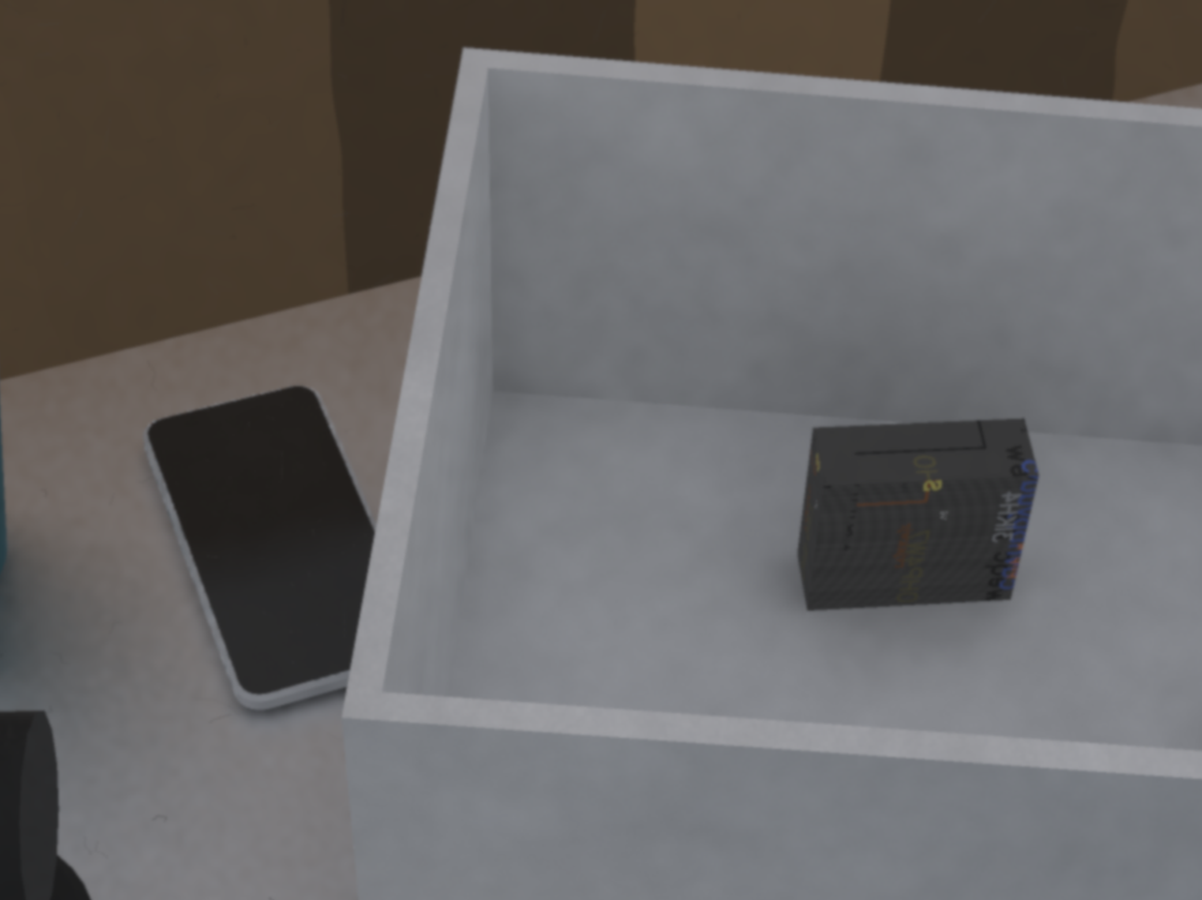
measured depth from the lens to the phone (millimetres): 974
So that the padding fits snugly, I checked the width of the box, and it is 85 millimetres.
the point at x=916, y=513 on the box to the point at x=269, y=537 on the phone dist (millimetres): 247
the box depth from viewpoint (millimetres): 942
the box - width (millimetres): 85
